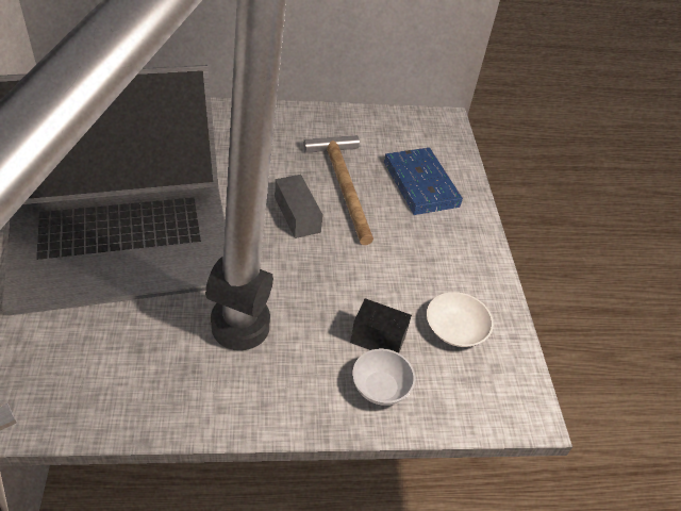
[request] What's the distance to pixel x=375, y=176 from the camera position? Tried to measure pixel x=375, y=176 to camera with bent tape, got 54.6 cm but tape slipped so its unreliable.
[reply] around 134.3 cm
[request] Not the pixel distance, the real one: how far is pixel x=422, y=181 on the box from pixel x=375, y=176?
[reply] around 9.8 cm
